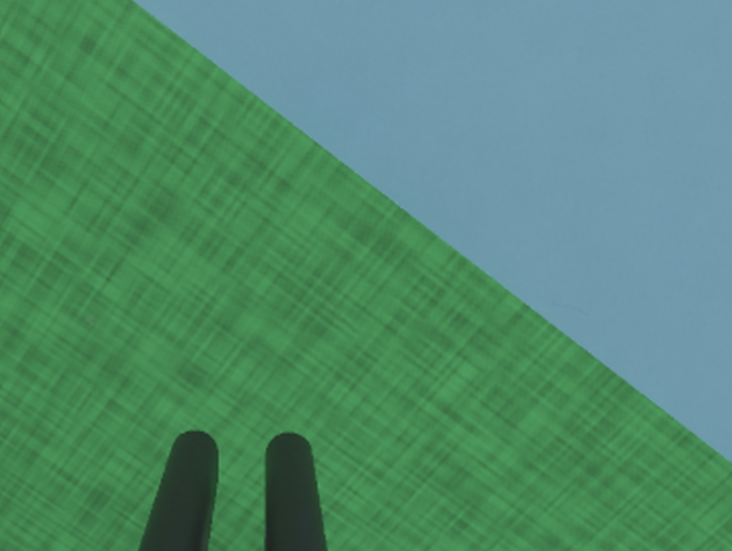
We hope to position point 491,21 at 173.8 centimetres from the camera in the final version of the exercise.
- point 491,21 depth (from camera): 16.5 centimetres
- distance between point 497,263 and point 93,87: 10 centimetres
